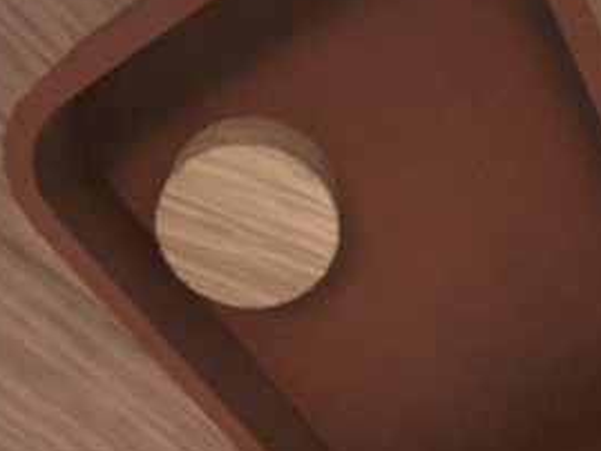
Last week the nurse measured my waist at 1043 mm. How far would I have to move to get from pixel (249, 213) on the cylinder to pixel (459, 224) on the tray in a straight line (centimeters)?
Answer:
7.7
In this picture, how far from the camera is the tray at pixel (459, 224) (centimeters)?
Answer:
26.5
